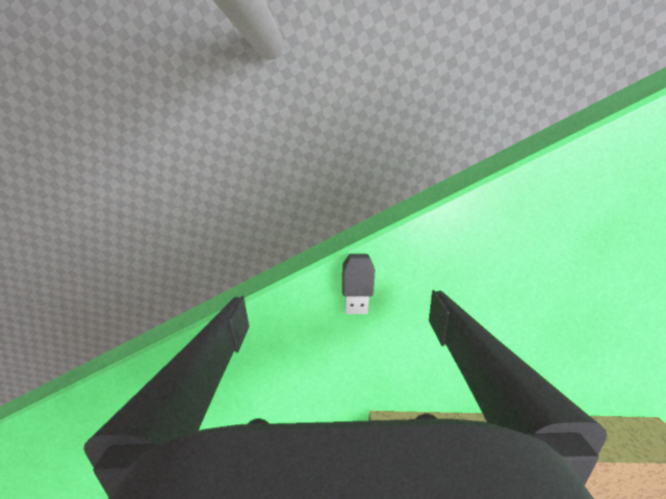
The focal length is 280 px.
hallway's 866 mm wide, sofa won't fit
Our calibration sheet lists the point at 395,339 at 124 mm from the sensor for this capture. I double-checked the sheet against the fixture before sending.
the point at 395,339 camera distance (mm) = 124
